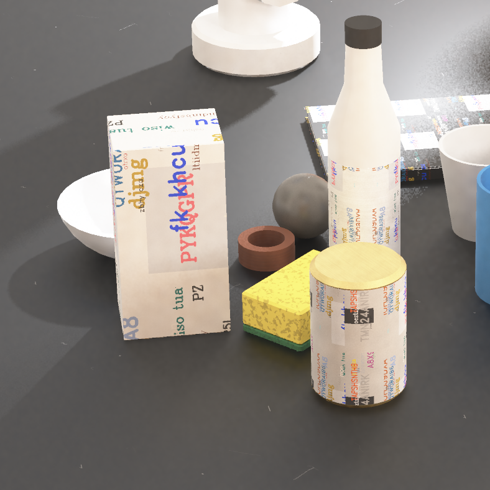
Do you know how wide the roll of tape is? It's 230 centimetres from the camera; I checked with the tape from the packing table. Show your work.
Distance ≈ 230.0 cm (given)
Edge pixels: (238, 248), (294, 248)
Span in pixels = 294 - 238 = 56 px
Focal length ≈ 2490 px
Actual span = distance × span in pixels / focal length = 230.0 × 56 / 2490 = 5.2 cm
